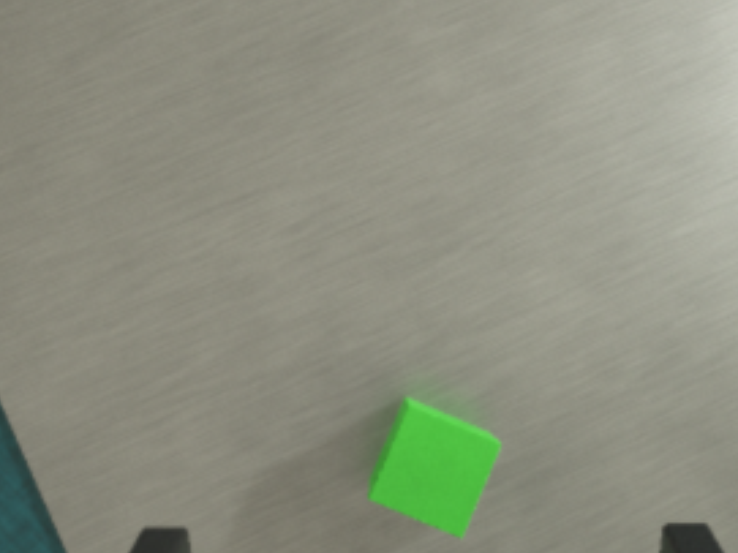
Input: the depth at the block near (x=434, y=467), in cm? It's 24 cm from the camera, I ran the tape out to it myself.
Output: 24
